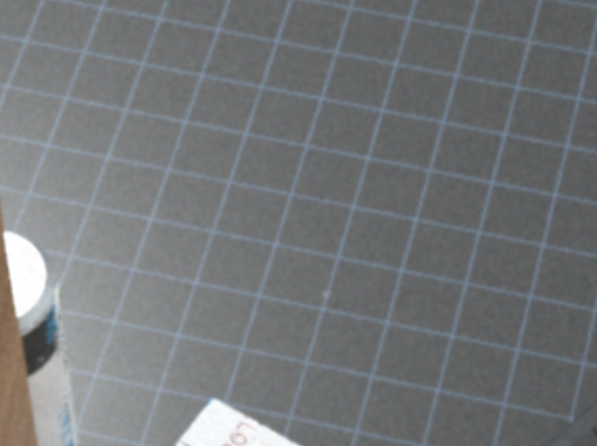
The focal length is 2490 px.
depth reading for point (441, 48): 1203 mm
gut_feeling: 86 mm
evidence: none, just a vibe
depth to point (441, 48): 1203 mm
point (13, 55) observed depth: 1200 mm
